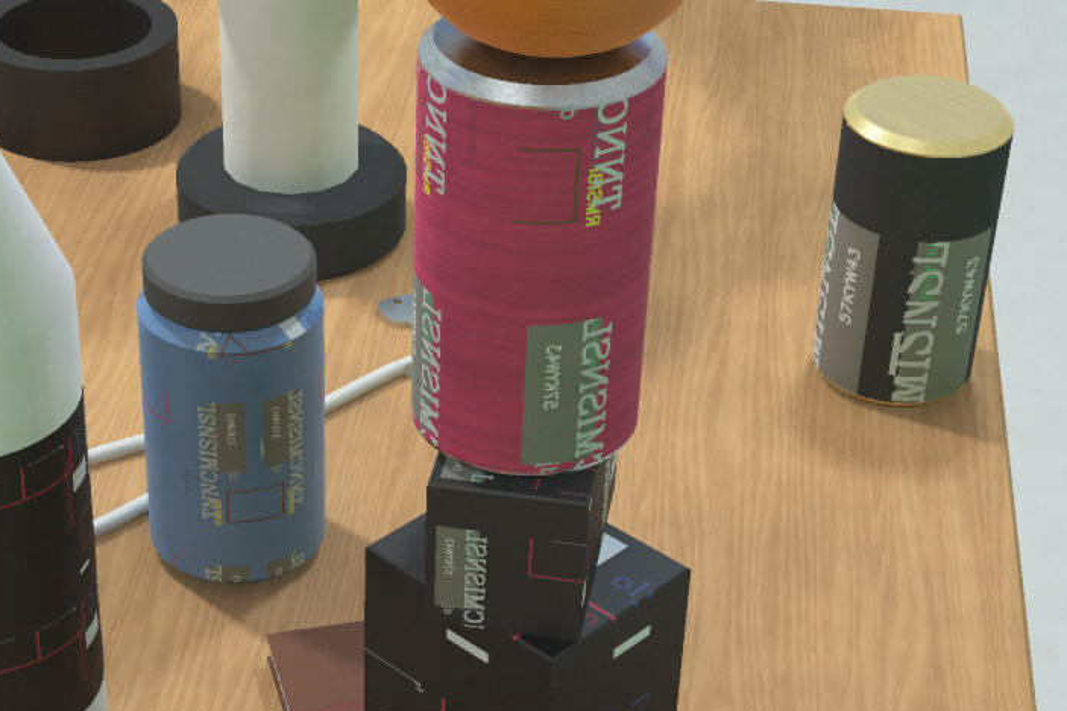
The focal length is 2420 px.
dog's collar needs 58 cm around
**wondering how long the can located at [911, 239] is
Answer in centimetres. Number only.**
13.4

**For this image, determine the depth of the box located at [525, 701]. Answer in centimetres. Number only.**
71.4

